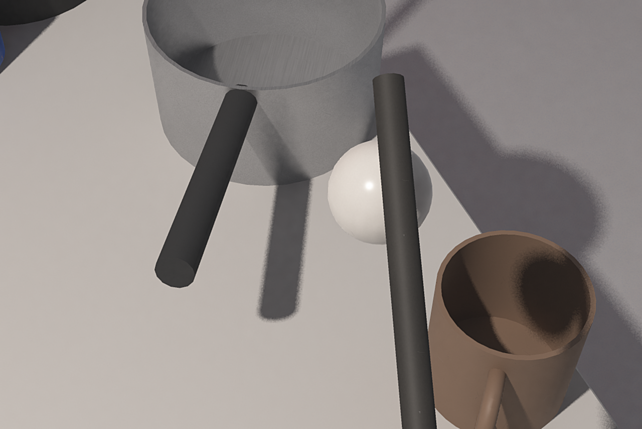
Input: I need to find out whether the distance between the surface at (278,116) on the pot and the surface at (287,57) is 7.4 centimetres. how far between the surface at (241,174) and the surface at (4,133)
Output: 18.6 centimetres
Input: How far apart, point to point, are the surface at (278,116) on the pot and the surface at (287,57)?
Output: 15 centimetres
